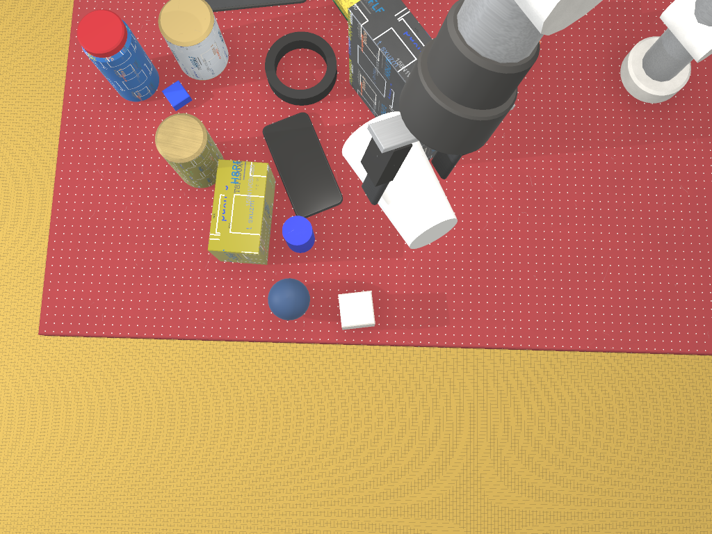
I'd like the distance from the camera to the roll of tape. 977 mm
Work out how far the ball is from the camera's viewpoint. 874 mm
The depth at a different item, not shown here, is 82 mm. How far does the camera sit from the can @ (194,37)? 876 mm
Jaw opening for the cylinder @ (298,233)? 40 mm
